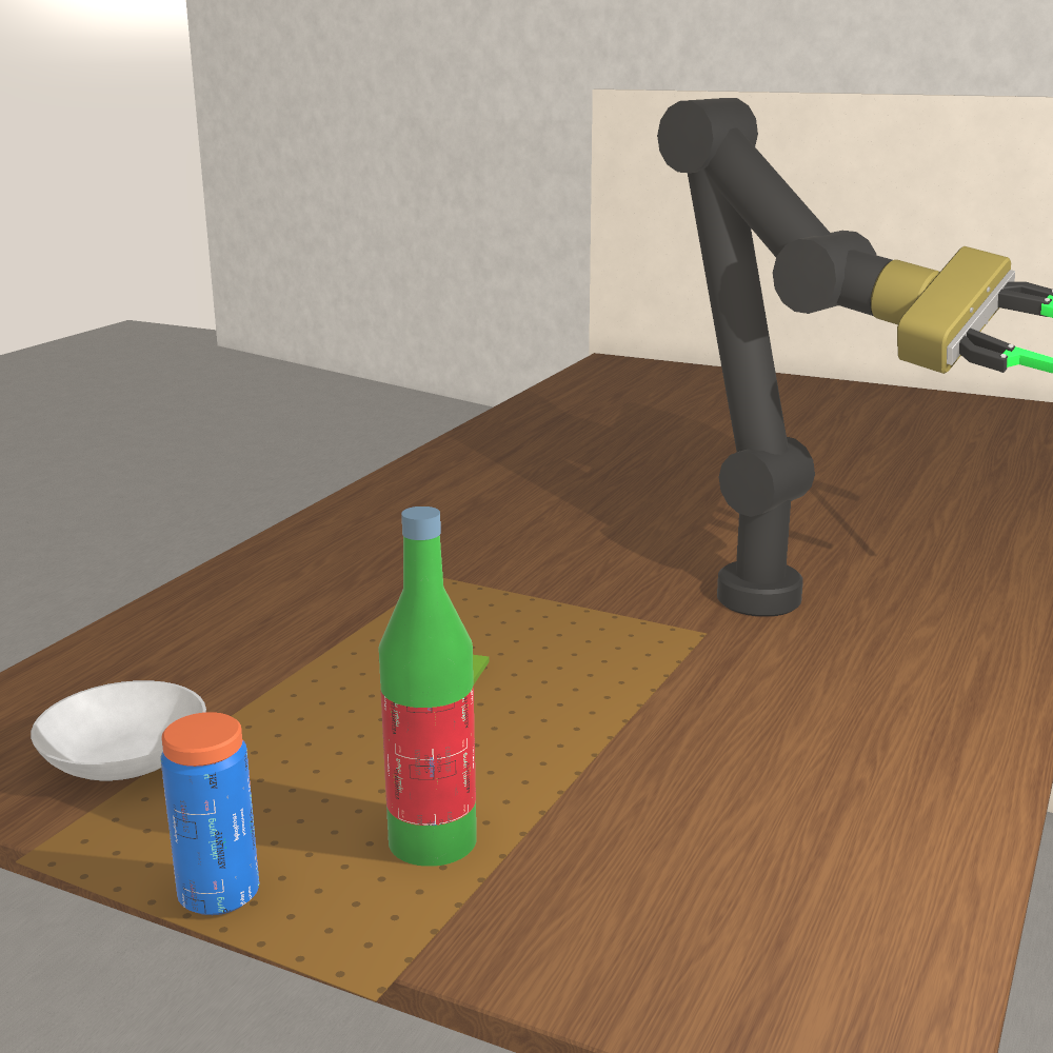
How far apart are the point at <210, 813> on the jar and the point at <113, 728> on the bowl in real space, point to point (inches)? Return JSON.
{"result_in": 13.5}
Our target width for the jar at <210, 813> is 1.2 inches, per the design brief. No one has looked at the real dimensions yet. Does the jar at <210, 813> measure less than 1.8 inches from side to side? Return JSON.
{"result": false}
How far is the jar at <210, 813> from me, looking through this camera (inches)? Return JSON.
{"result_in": 38.8}
